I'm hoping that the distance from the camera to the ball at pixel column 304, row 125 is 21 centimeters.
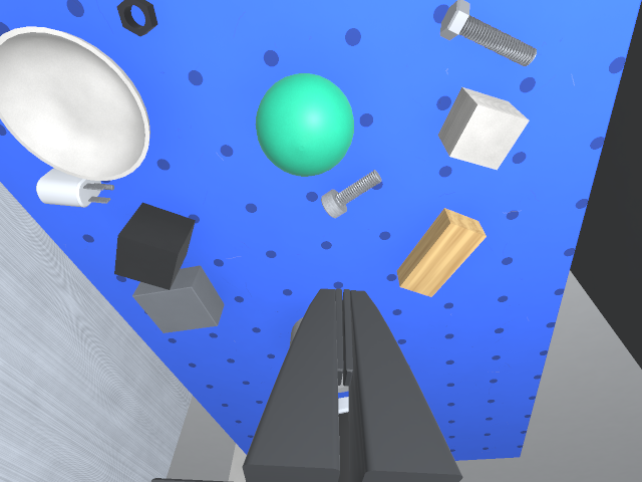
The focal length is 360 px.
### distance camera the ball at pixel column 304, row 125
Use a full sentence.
In camera coordinates, the ball at pixel column 304, row 125 has a depth of 21.4 centimeters.

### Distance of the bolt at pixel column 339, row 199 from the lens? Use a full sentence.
Along the camera's viewing axis, the bolt at pixel column 339, row 199 is 30.3 centimeters out.

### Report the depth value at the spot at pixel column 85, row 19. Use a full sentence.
The distance from the camera to the spot at pixel column 85, row 19 is 23.9 centimeters.

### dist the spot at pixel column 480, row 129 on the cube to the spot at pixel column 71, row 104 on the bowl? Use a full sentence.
The segment joining the spot at pixel column 480, row 129 on the cube and the spot at pixel column 71, row 104 on the bowl has a length of 29.7 centimeters.

